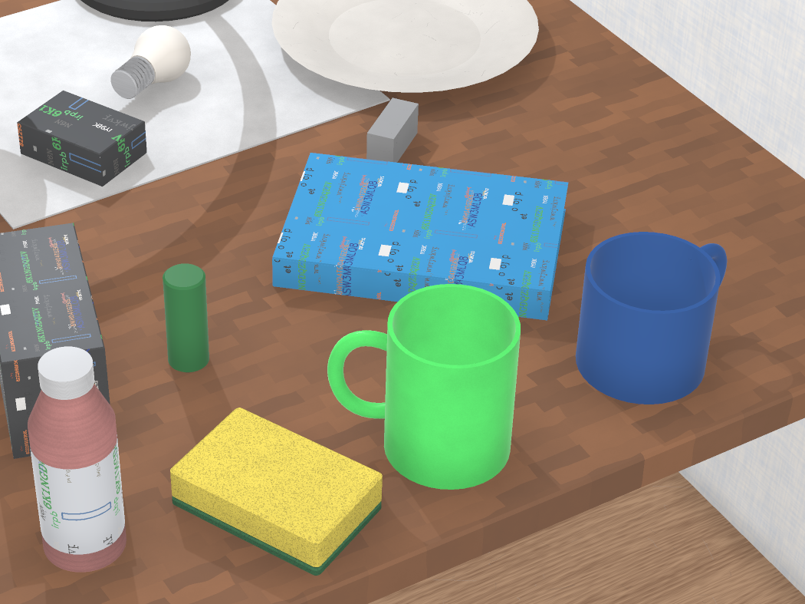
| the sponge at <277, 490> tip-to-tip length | 0.114 m. |
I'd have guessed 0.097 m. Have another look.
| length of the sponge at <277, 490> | 0.114 m. |
